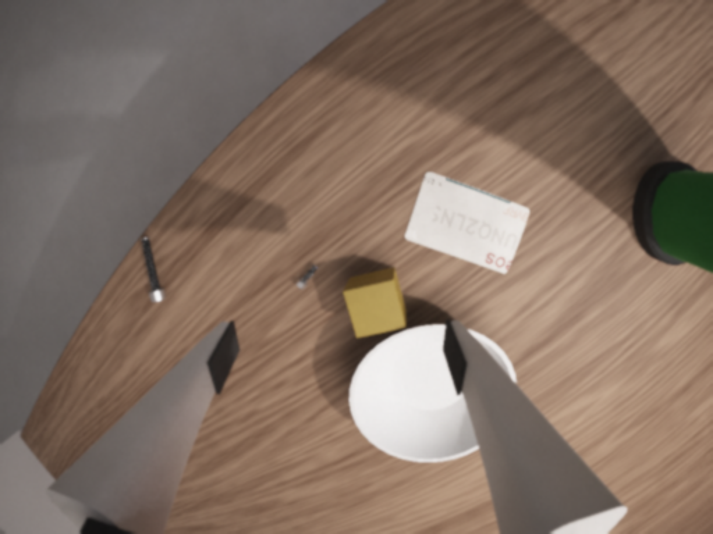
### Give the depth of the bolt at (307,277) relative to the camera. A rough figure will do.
About 11 inches

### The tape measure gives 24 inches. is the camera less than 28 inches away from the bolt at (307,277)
Yes

